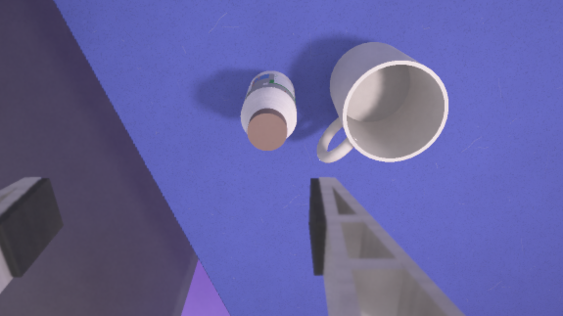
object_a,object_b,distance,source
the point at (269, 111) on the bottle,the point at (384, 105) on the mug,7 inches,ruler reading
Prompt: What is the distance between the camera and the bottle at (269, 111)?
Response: 14 inches.

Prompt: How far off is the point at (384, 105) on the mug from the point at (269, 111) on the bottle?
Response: 7 inches.

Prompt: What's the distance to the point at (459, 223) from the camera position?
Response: 21 inches.

